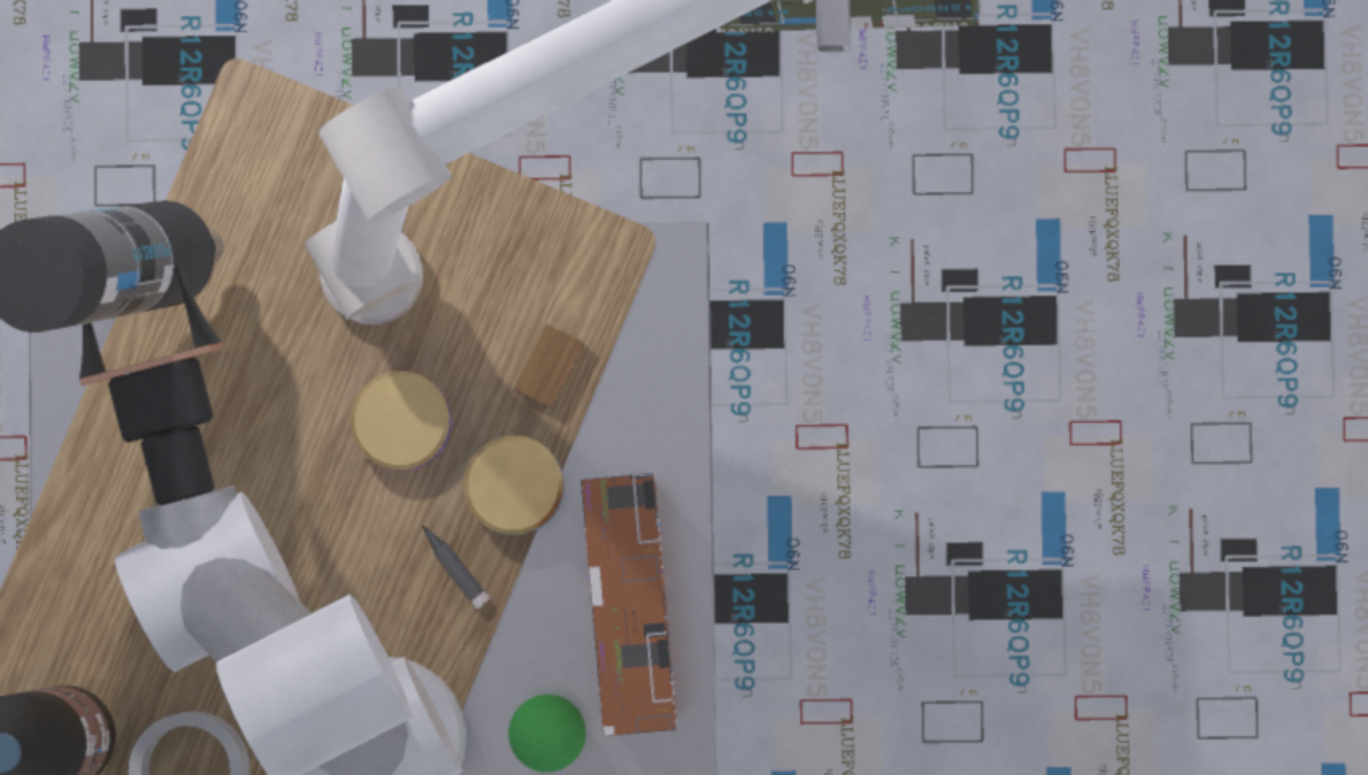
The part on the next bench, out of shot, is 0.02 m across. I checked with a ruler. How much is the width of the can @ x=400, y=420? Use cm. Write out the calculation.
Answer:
Depth ≈ 315.6 cm
Opposite edges: (350, 421), (450, 421)
Apparent span = 450 - 350 = 100 px
Focal length ≈ 3680 px
Actual span = depth × apparent span / focal length = 315.6 × 100 / 3680 = 8.6 cm
